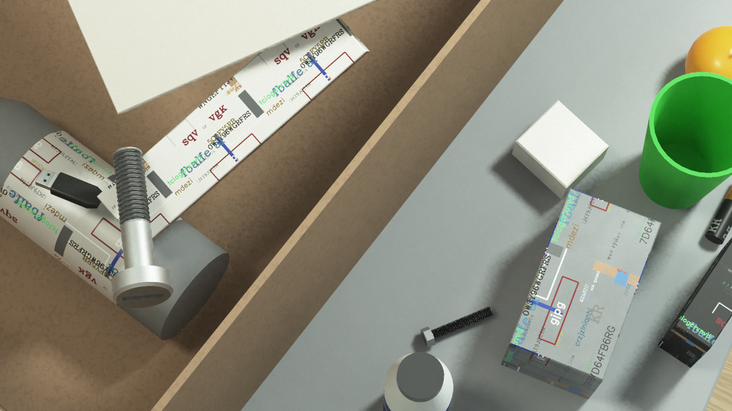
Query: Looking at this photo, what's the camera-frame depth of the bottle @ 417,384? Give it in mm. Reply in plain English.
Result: Its depth is about 1002 mm.
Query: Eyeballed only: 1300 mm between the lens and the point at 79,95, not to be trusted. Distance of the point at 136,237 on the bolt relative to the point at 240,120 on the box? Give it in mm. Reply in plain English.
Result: 105 mm or so.
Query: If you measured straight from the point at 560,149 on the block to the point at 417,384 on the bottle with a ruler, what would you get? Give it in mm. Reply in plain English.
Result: About 243 mm apart.
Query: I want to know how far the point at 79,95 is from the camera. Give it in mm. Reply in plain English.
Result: 1198 mm from the camera.
